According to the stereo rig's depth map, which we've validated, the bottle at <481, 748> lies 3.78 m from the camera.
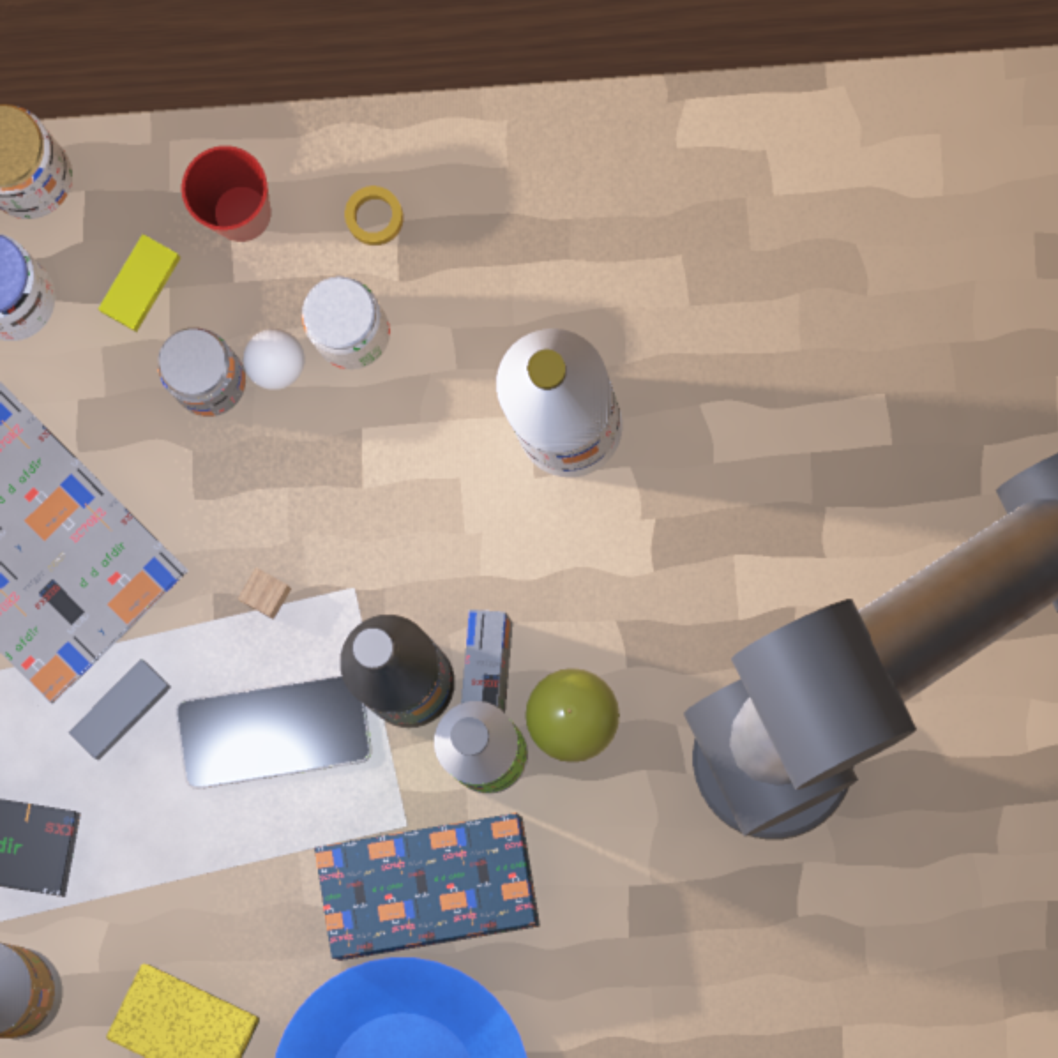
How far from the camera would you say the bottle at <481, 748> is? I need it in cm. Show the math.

Distance from the camera = 378.0 cm (your figure)
Answer: 378.0 cm
